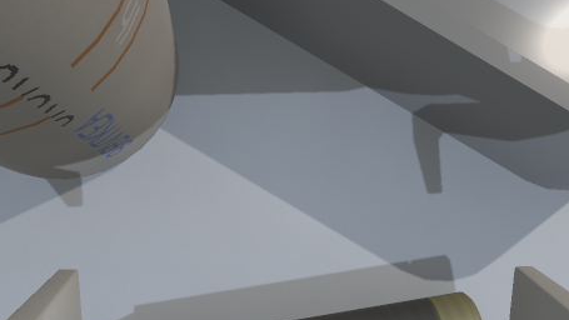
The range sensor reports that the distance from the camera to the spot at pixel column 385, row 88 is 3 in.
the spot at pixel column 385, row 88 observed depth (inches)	3
